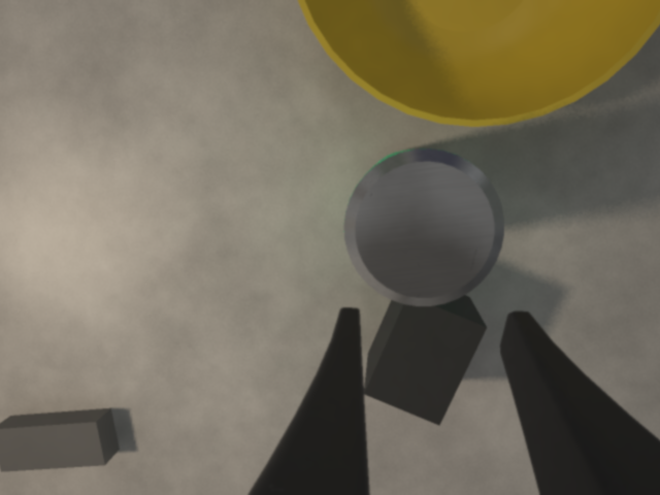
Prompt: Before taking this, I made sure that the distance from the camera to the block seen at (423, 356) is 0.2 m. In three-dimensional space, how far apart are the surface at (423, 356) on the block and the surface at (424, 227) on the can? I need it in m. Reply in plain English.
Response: Straight-line distance, the surface at (423, 356) on the block to the surface at (424, 227) on the can: 0.083 m.

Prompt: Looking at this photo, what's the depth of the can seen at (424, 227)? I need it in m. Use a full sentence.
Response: The range from the camera to the can seen at (424, 227) is 0.132 m.

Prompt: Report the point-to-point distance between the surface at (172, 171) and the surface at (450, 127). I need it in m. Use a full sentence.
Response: The Euclidean distance from the surface at (172, 171) to the surface at (450, 127) measures 0.124 m.

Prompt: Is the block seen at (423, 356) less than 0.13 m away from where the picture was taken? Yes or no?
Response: no

